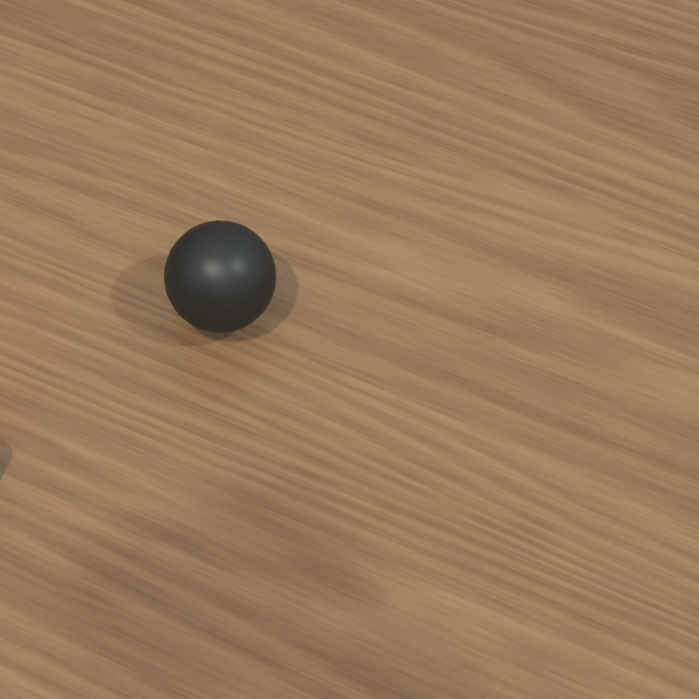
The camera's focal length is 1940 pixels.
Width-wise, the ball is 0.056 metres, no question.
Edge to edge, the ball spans 0.056 metres.
